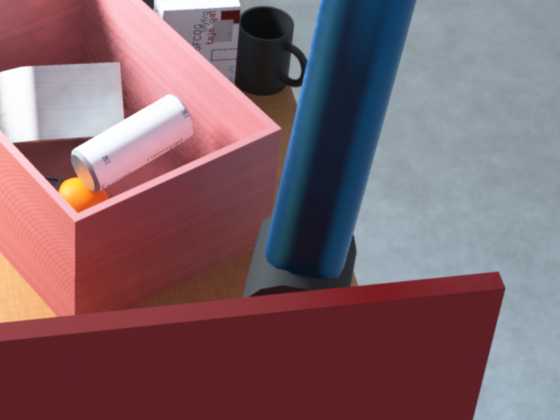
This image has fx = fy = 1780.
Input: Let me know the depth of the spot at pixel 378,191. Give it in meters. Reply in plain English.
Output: Approximately 3.39 m.
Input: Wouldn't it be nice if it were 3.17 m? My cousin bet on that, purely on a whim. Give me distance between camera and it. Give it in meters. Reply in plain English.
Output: 3.39 m, roughly.
